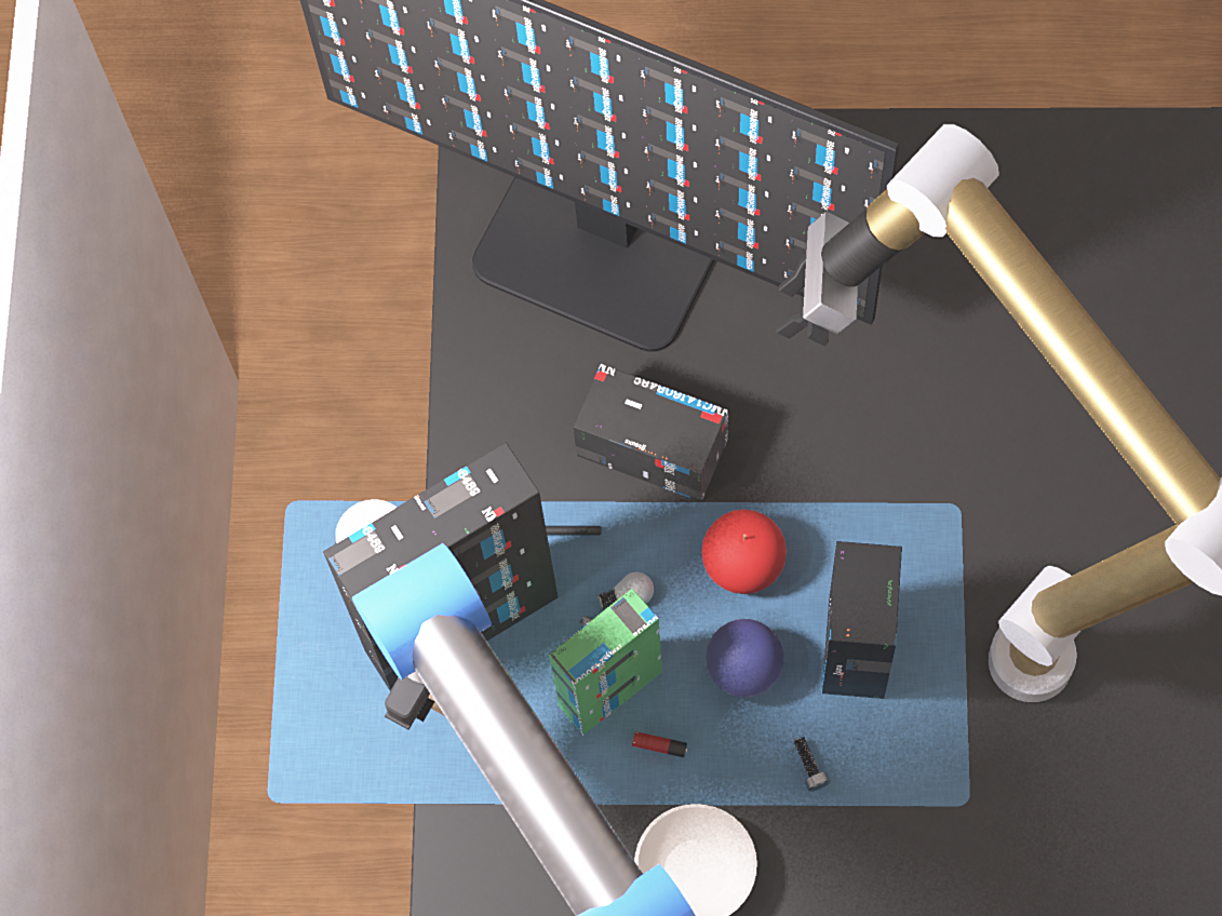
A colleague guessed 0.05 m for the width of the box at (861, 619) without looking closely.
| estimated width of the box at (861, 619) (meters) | 0.06 |
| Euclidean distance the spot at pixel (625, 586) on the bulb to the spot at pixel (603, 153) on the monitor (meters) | 0.4 |
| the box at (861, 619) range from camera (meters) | 2.37 |
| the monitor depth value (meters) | 2.48 |
